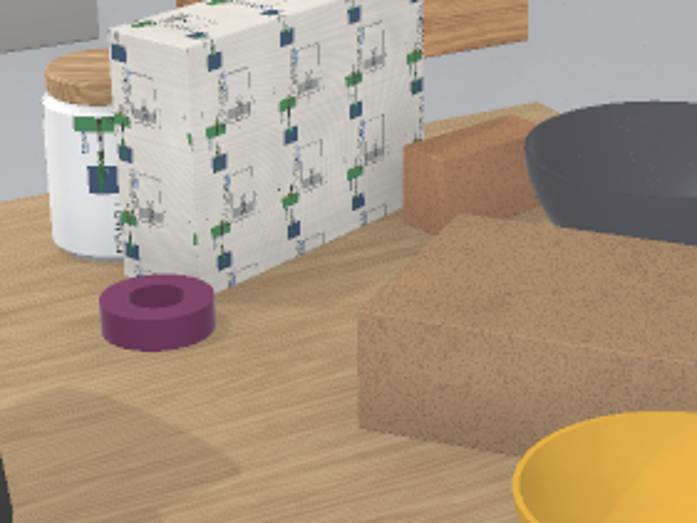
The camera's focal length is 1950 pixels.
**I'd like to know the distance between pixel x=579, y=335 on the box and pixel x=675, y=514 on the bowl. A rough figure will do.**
around 10 centimeters

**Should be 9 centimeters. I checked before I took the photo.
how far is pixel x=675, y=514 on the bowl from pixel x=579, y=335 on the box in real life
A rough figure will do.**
9 centimeters

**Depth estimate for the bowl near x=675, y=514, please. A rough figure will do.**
around 79 centimeters

